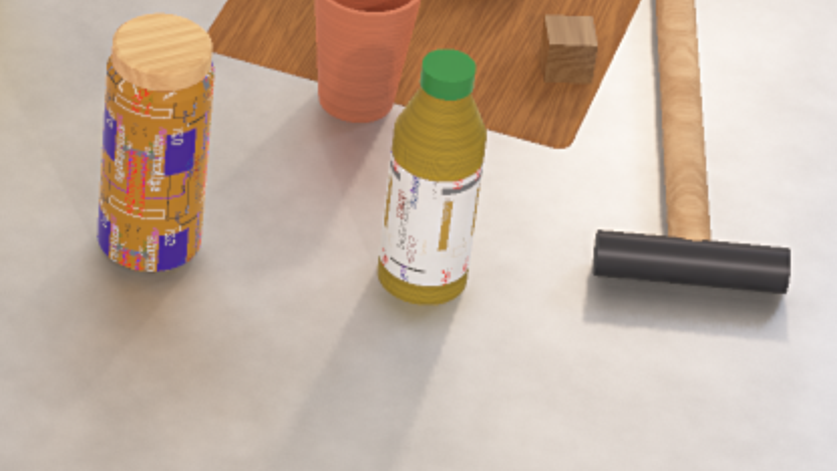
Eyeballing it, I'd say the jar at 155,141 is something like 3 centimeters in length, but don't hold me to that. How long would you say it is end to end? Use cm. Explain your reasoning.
Distance: about 204.9 cm
Opposite edges: (145, 271), (165, 14)
Apparent size = sqrt((165 - 145)^2 + (271 - 14)^2) = 258 px
Focal length: about 3590 px
Real size = distance * apparent size / focal length = 204.9 * 258 / 3590 = 14.7 cm
